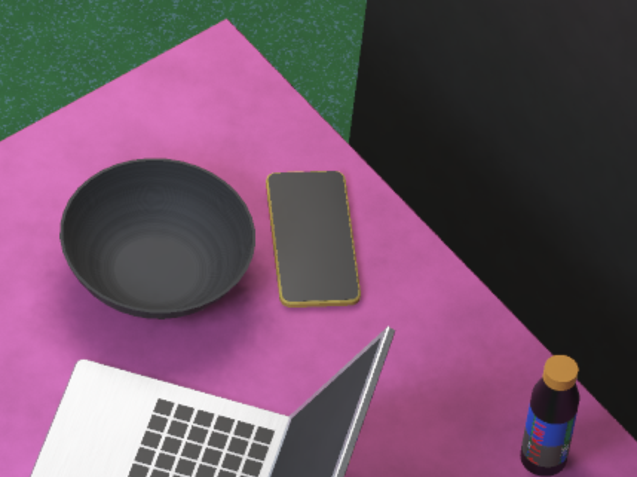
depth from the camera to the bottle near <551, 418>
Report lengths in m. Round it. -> 3.9m.
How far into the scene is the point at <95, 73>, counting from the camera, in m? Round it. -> 5.4m.
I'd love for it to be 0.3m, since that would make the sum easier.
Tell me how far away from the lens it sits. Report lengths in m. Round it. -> 5.4m.
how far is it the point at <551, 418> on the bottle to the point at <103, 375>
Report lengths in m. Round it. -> 0.4m.
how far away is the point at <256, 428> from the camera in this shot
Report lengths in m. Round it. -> 4m.
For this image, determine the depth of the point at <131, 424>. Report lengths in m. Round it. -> 4m.
